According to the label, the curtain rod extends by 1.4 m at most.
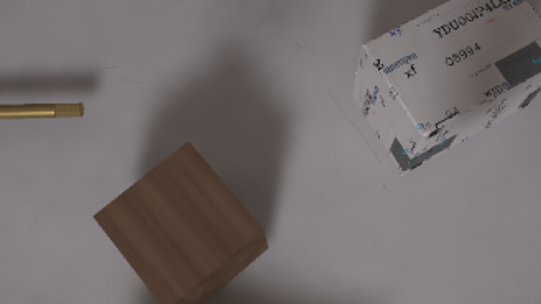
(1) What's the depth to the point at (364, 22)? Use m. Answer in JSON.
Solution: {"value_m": 0.285}
